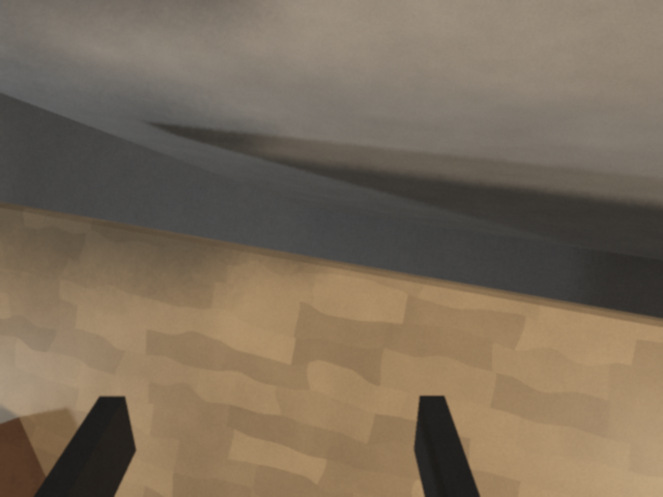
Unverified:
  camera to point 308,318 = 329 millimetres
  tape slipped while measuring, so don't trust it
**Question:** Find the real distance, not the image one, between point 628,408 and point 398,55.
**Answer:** Roughly 147 millimetres

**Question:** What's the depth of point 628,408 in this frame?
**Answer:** Roughly 164 millimetres

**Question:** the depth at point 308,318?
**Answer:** Roughly 195 millimetres

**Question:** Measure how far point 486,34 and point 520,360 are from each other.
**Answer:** Roughly 116 millimetres

